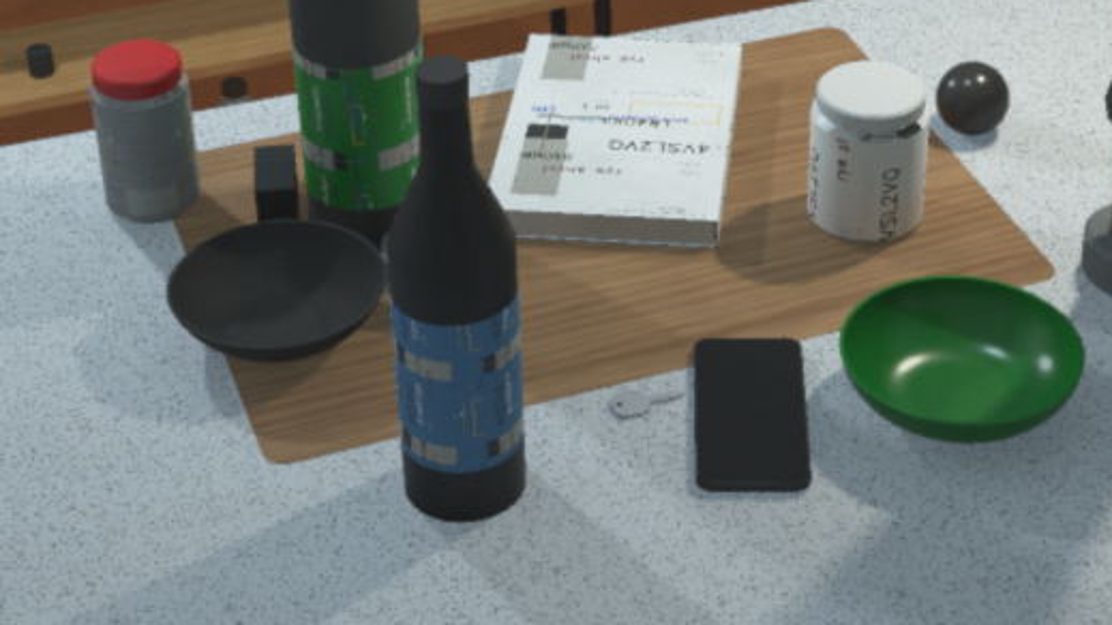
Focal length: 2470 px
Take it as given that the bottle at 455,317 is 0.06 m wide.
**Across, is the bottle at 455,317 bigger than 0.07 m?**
no

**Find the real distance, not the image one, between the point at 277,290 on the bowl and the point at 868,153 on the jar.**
roughly 0.34 m

